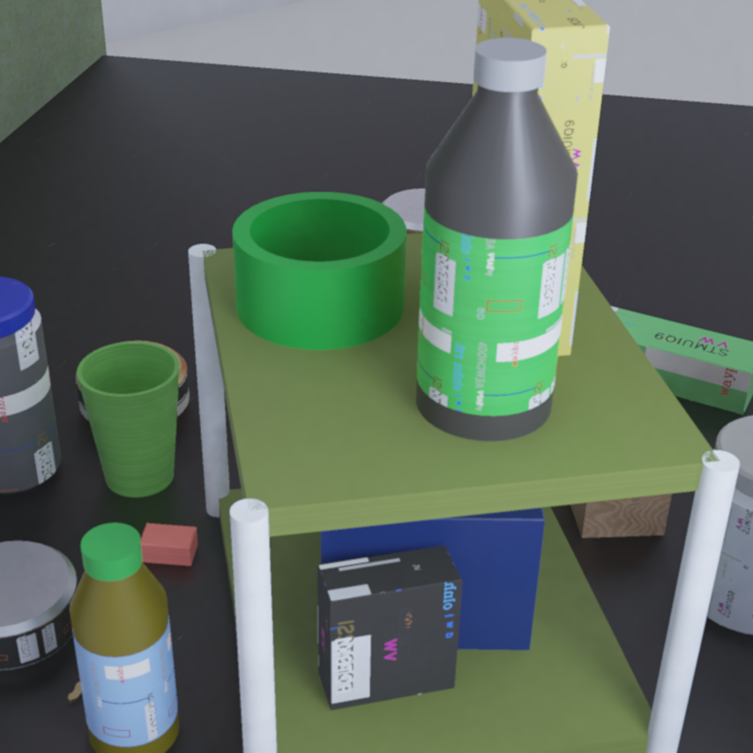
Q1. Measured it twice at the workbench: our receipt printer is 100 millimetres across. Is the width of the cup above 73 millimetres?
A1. no

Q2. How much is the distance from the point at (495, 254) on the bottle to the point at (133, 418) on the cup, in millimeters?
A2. 367

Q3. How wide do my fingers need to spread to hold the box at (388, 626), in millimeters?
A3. 78

